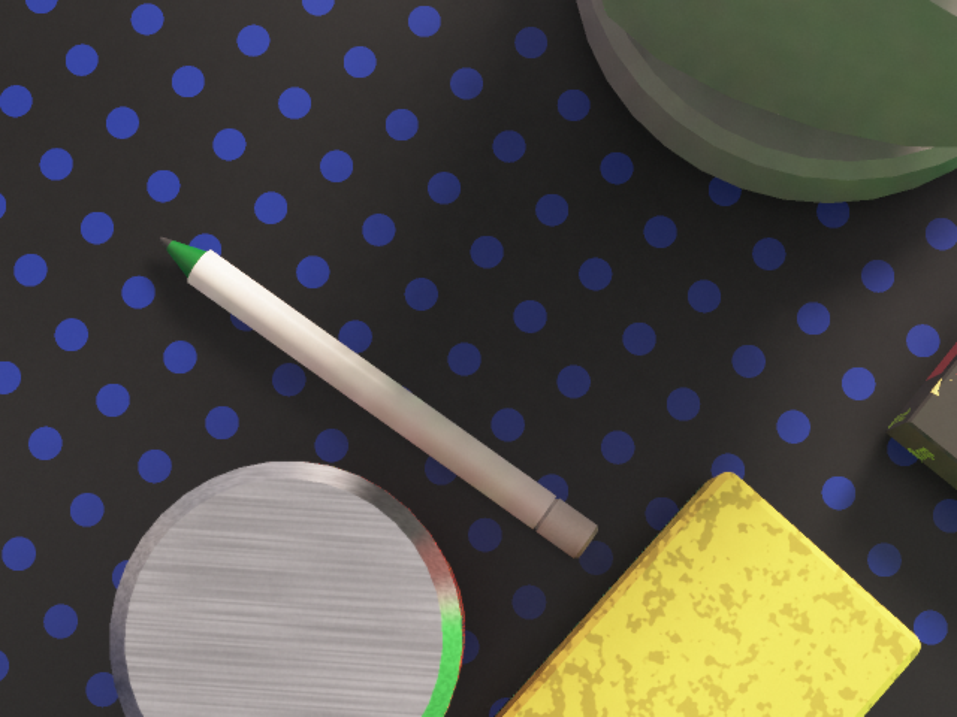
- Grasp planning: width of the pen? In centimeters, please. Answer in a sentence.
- The physical width of the pen comes out to 1 centimetre.
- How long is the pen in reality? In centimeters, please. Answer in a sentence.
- The span of the pen along its longest direction is 14.2 centimetres.
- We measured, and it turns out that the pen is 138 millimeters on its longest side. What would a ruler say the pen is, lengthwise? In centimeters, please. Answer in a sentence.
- Along its longest axis, the pen measures 13.8 centimetres.
